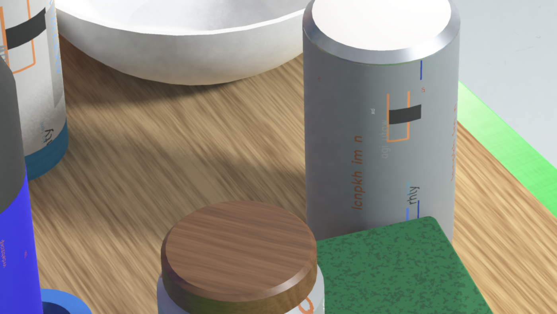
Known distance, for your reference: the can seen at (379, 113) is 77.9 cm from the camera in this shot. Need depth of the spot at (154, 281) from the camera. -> It's 83.2 cm away.
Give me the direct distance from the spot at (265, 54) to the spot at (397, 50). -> Straight line: 13.2 cm.
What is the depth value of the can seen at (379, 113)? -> According to the information above, 77.9 cm.
